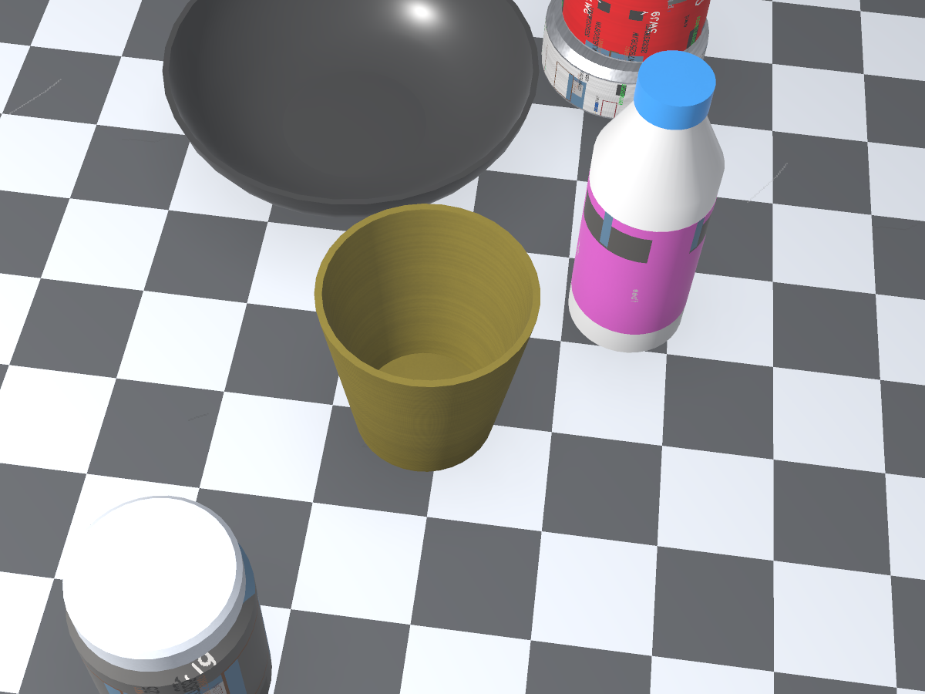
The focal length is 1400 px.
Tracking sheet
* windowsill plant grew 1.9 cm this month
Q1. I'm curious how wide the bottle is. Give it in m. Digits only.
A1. 0.053

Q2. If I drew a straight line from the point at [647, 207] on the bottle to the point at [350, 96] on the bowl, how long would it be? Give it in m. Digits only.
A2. 0.224

